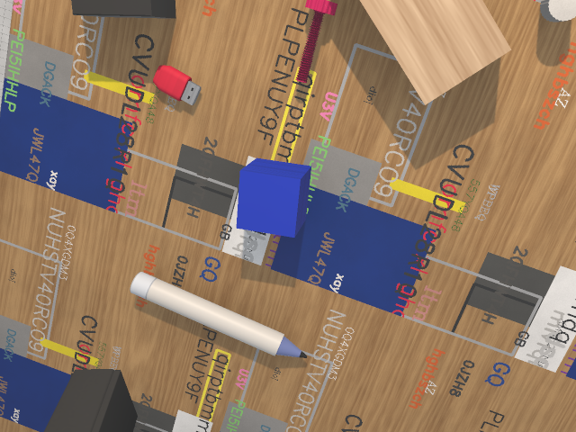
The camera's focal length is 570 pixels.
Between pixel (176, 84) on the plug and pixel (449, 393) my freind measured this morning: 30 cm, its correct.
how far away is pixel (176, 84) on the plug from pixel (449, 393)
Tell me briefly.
30 cm
